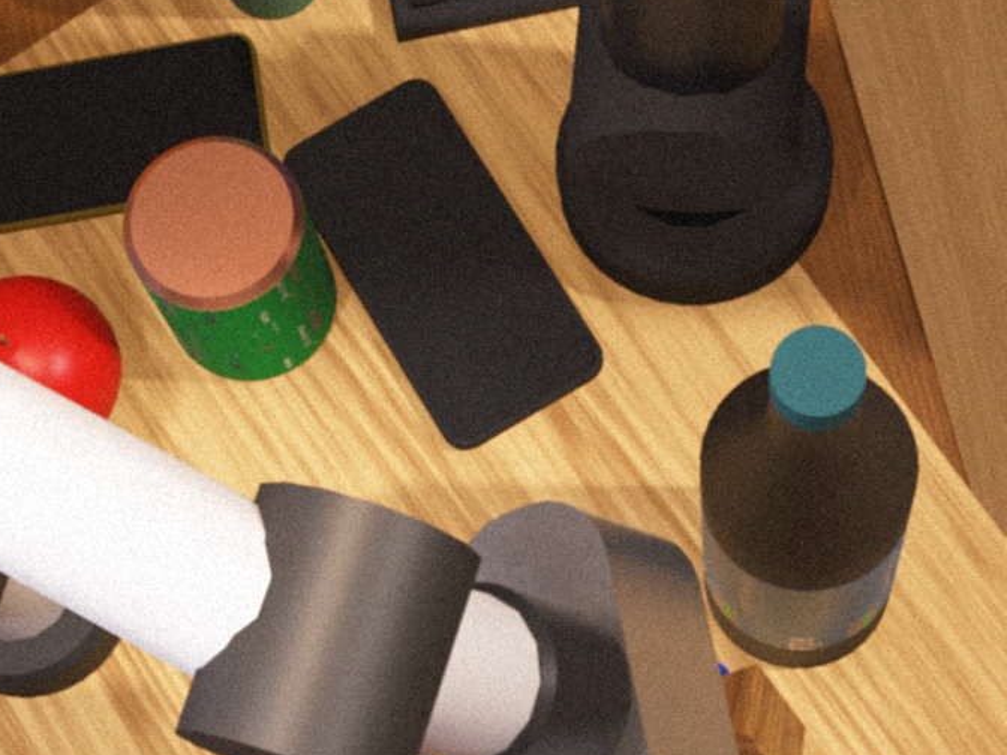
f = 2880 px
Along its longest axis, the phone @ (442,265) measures 0.16 m.
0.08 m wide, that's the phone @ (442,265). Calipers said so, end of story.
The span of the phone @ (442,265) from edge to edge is 0.08 m.
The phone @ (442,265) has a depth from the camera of 1.3 m.
